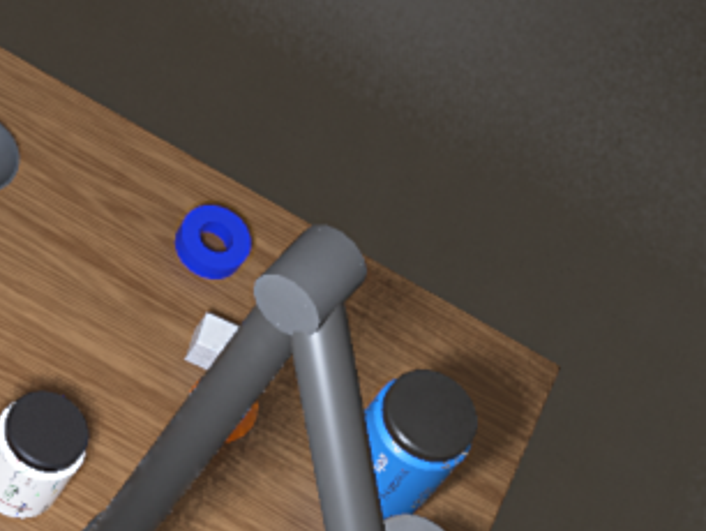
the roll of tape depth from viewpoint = 10.7 ft
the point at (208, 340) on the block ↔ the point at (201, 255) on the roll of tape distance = 0.3 ft
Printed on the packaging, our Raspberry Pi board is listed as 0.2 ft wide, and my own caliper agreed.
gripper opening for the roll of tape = 0.2 ft
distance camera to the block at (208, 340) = 10.5 ft
